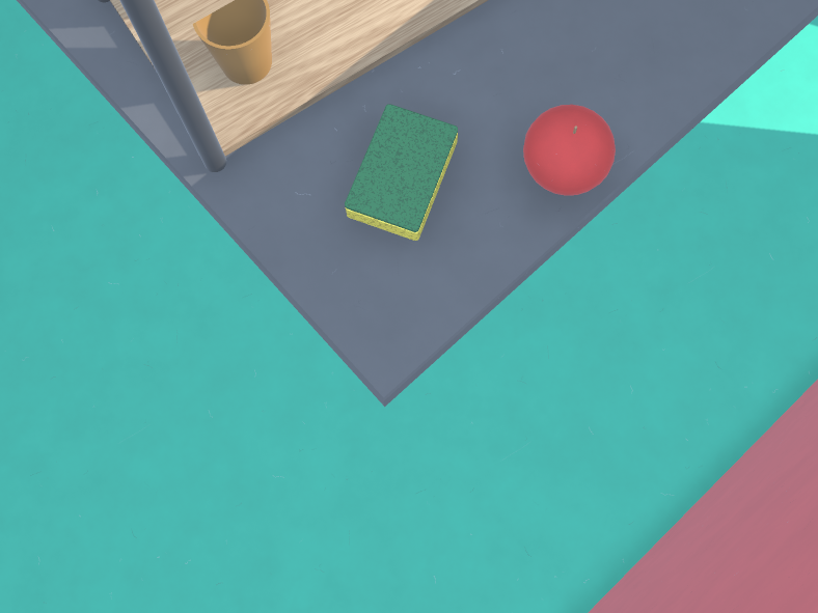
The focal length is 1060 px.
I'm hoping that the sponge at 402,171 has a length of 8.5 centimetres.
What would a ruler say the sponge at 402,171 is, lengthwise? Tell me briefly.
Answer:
It's about 10.9 centimetres long.
